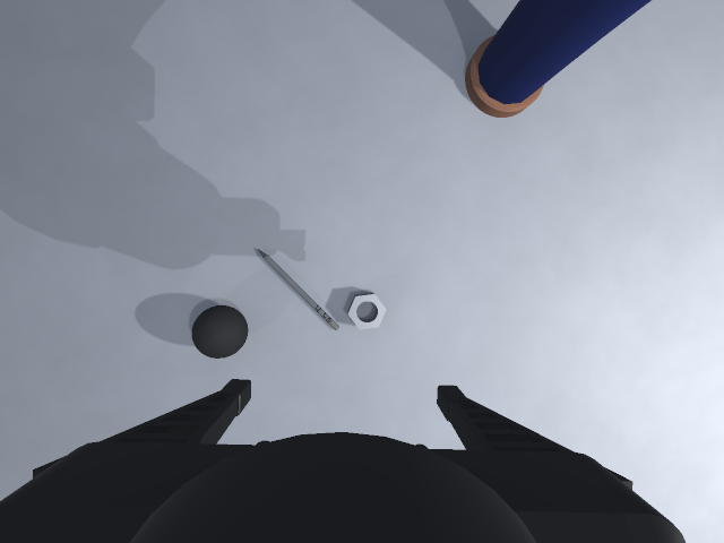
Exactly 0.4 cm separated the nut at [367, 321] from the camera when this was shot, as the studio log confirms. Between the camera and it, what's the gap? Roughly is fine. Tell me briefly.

About 0.4 m, going by the photo. Is 0.4 cm a typo?

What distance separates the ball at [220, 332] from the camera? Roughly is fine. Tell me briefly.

Its depth is about 0.35 m.

